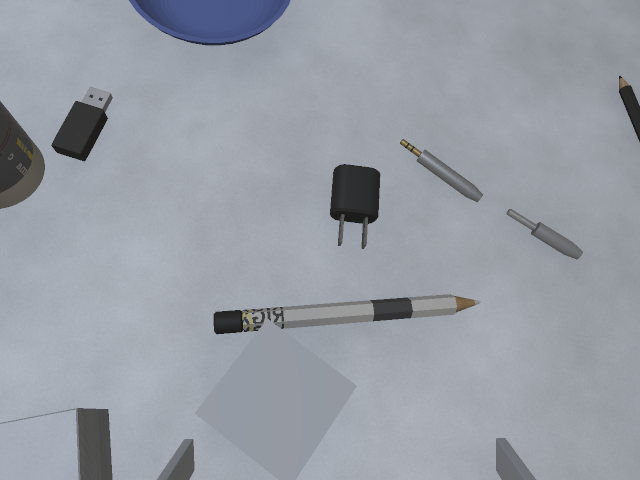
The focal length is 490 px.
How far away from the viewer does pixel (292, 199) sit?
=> 0.271 m
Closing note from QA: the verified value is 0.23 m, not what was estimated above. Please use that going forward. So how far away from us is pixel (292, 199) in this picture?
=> 0.23 m
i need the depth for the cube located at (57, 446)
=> 0.153 m
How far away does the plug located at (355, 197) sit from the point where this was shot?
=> 0.219 m
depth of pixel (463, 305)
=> 0.215 m
